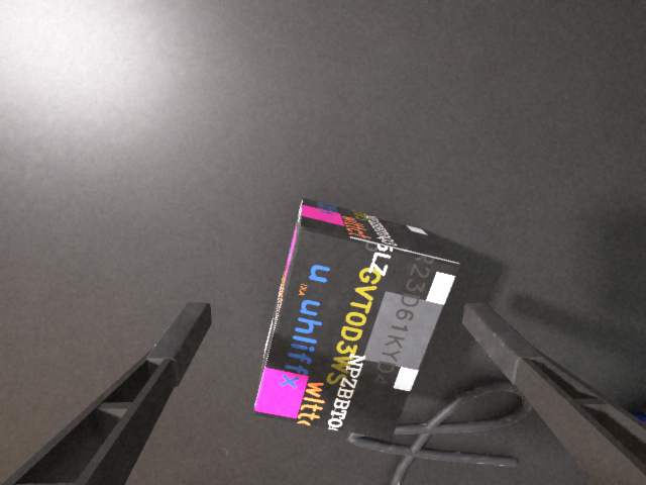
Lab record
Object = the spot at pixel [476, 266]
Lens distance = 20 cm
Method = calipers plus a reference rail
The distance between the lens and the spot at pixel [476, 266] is 20 cm.
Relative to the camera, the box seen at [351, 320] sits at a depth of 14 cm.
